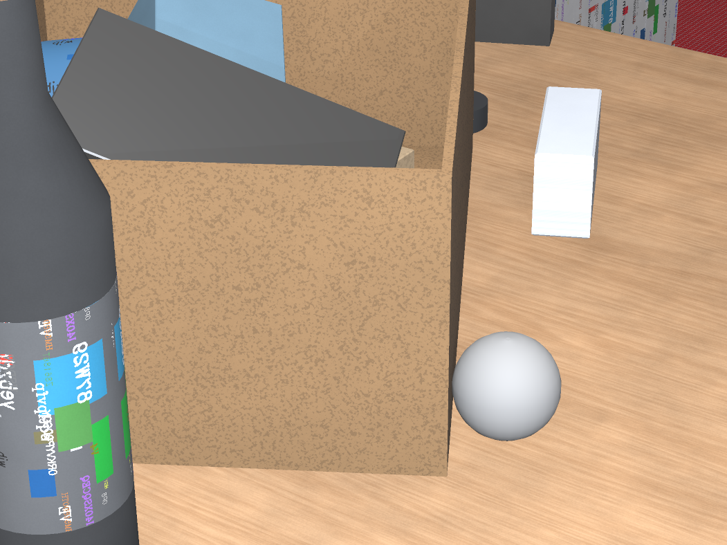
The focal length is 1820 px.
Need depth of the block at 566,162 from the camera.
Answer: 112.6 centimeters
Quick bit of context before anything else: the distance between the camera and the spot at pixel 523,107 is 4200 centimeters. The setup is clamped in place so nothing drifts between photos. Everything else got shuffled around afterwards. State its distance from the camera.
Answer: That 4200 centimeters doesn't fit this picture. I'd estimate 133.4 centimeters.
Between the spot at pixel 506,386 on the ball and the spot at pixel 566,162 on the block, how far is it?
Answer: 25.1 centimeters
